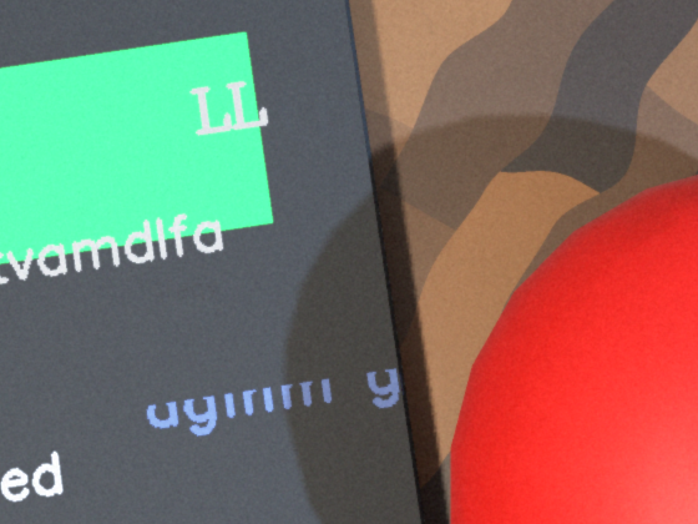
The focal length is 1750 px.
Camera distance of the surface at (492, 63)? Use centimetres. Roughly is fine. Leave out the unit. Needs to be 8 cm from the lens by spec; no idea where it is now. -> 26
